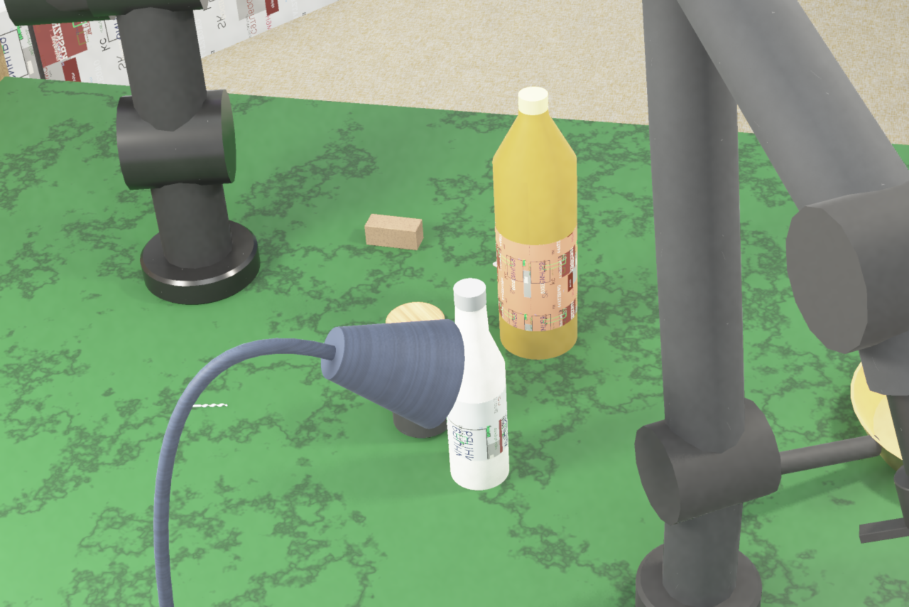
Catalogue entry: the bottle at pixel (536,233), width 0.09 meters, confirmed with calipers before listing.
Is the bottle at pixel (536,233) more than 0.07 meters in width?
yes
